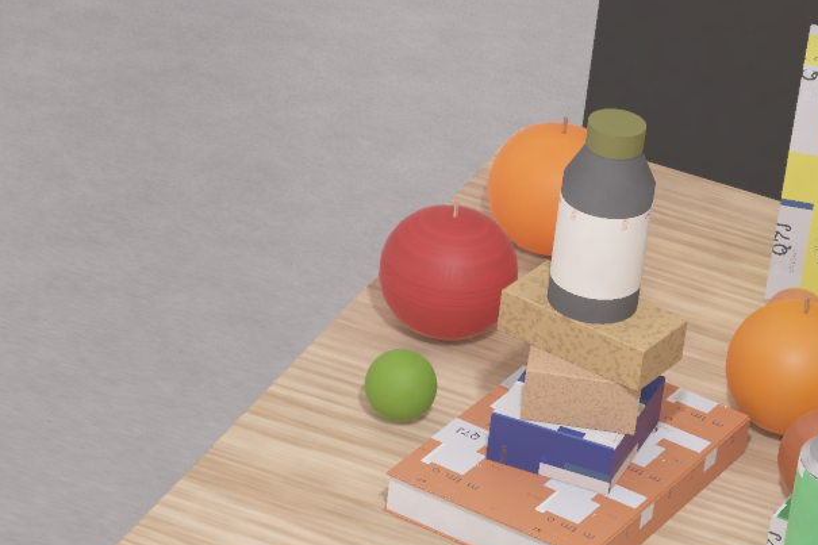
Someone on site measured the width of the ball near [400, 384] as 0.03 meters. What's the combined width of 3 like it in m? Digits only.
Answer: 0.09
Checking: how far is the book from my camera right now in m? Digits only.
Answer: 1.58
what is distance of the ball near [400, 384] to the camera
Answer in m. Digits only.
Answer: 1.63
